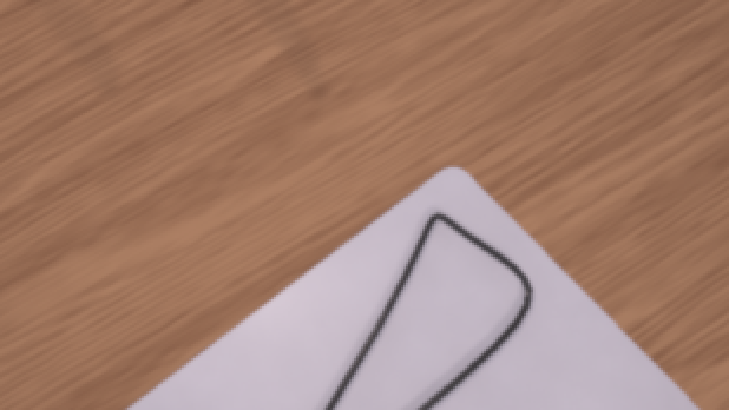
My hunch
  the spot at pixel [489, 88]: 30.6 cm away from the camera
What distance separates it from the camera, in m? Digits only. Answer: 0.287
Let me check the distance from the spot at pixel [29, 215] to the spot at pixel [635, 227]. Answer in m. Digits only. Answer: 0.298
